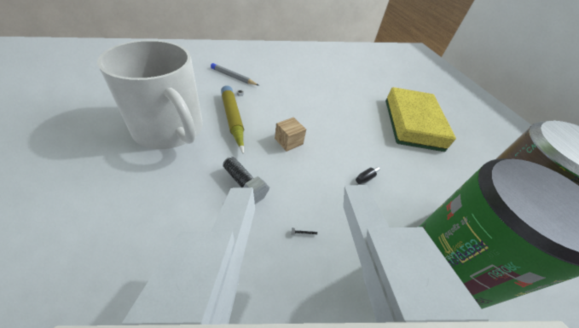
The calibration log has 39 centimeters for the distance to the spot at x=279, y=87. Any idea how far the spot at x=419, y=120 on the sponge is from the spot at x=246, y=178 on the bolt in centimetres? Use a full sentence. The distance from the spot at x=419, y=120 on the sponge to the spot at x=246, y=178 on the bolt is 24 centimeters.
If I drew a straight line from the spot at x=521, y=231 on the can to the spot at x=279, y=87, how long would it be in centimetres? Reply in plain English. Straight-line distance, the spot at x=521, y=231 on the can to the spot at x=279, y=87: 34 centimeters.
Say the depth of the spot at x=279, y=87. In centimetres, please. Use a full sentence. The scene depth at the spot at x=279, y=87 is 39 centimeters.
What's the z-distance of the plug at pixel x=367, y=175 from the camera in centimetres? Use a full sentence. The range from the camera to the plug at pixel x=367, y=175 is 27 centimeters.
